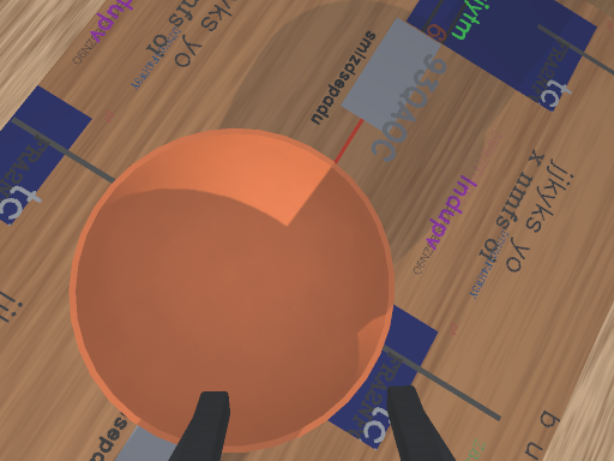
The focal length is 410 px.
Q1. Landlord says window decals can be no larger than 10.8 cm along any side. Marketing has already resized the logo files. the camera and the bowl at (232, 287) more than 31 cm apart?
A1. no

